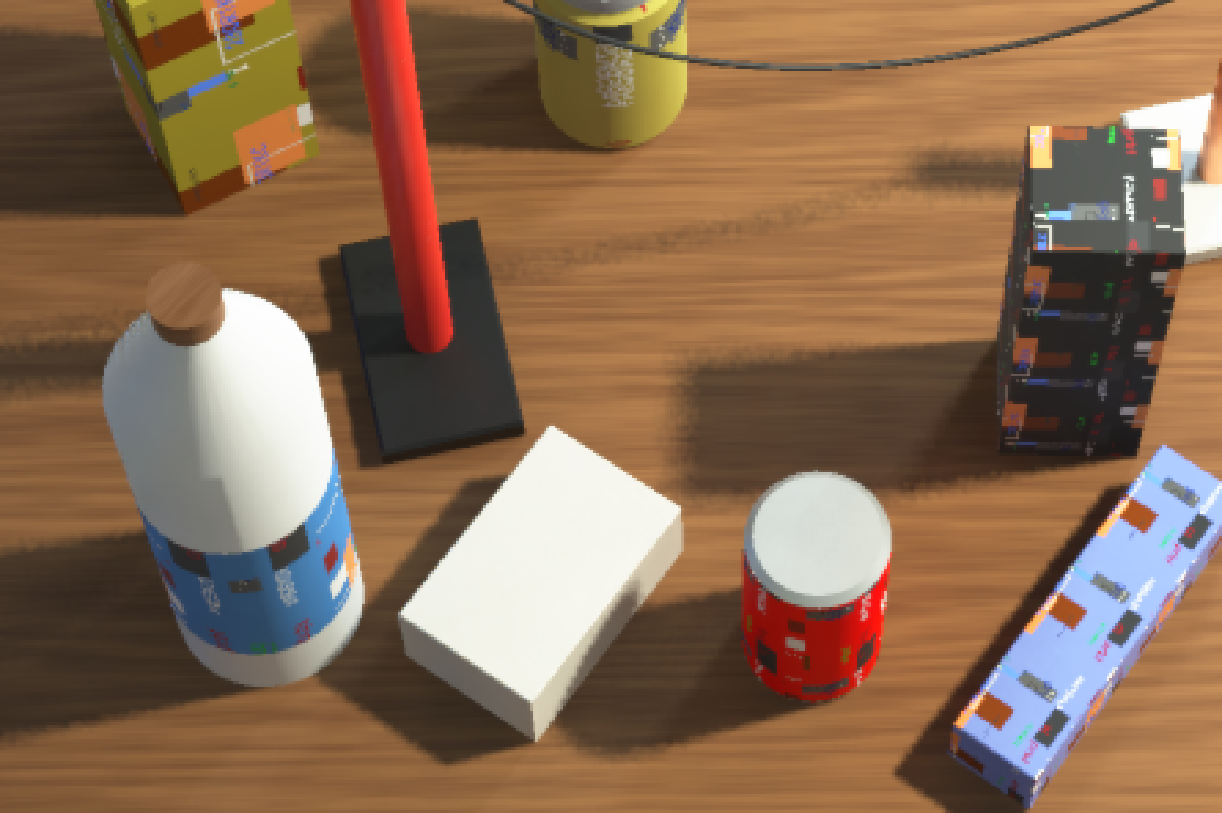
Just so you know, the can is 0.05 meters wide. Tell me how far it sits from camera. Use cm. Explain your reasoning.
Actual span = 5.0 cm, as given
Endpoints: (746, 584), (886, 590)
Apparent span = sqrt((886 - 746)^2 + (590 - 584)^2) = 140 px
Focal length ≈ 3480 px
Depth = focal length * actual span / apparent span = 3480 * 5.0 / 140 = 124.3 cm
